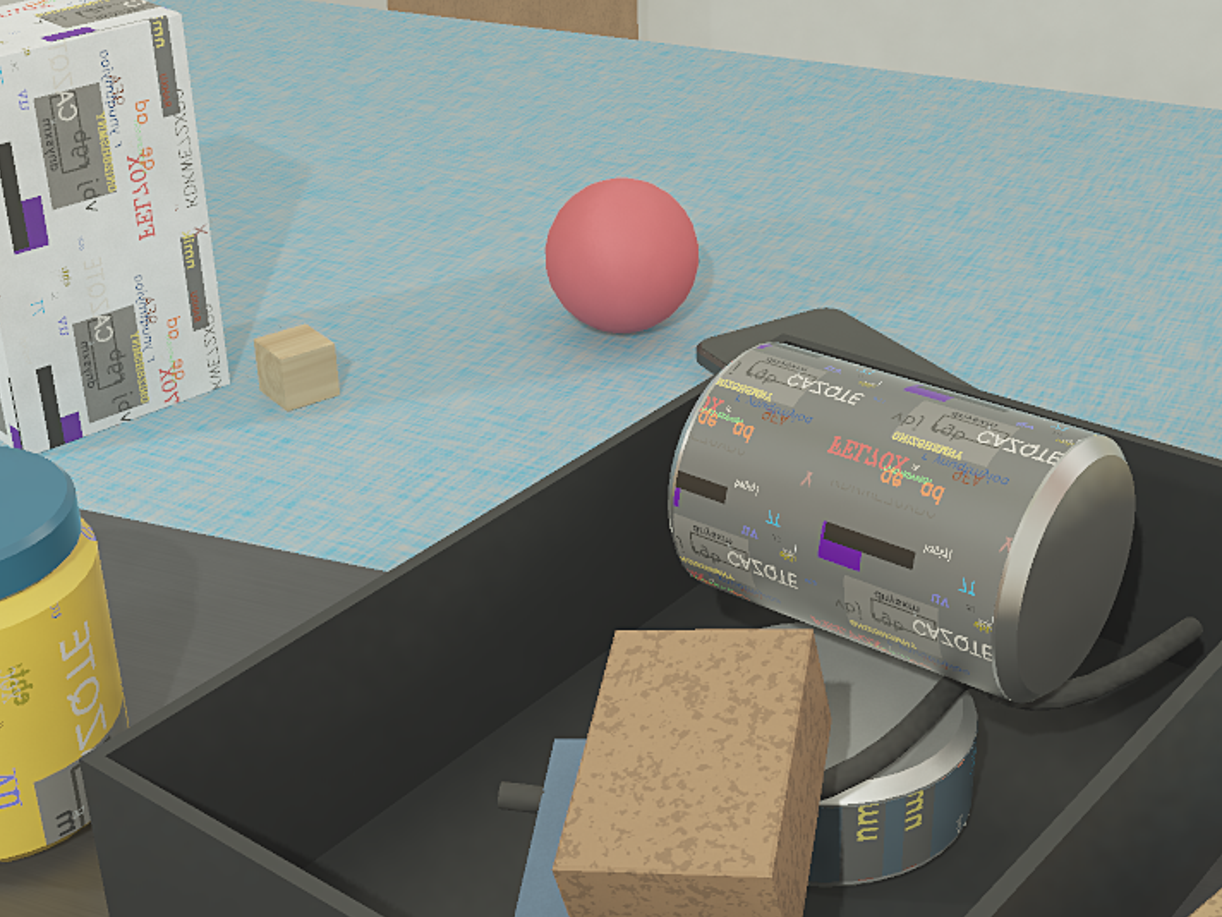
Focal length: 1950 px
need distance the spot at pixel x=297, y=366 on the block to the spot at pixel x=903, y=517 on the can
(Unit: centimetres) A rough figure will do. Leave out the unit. 35
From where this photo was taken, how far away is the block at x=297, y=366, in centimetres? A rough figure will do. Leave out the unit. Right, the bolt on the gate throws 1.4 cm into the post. 79
